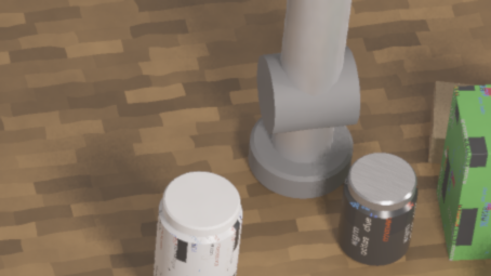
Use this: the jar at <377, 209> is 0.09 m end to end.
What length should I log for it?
0.09 m
